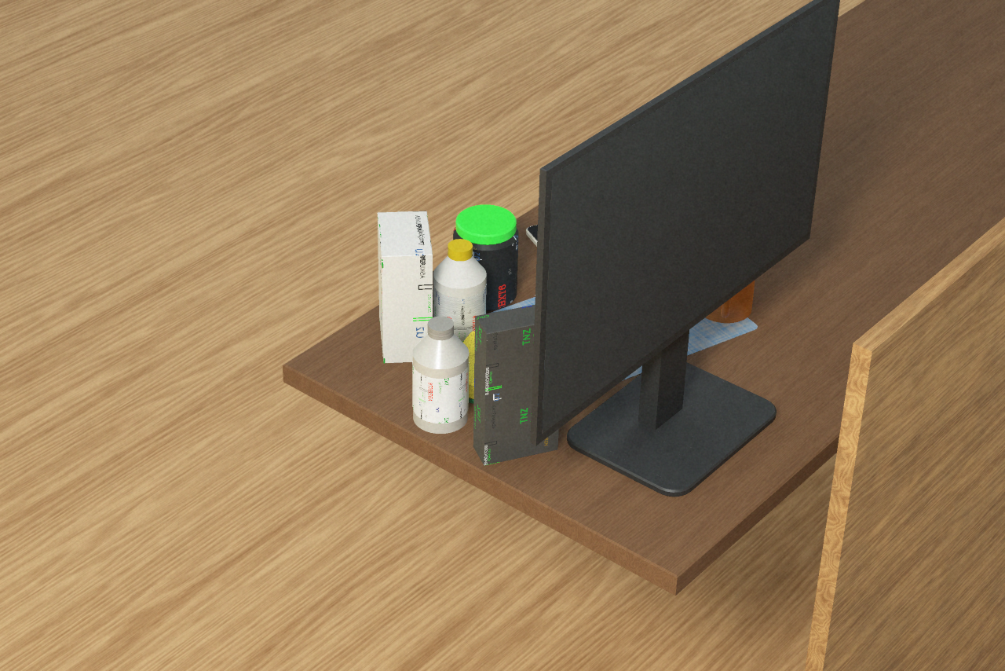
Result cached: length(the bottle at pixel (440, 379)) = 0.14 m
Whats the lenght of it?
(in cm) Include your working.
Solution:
Physical size = 14.0 cm (from the question)
So the length is 14.0 cm.
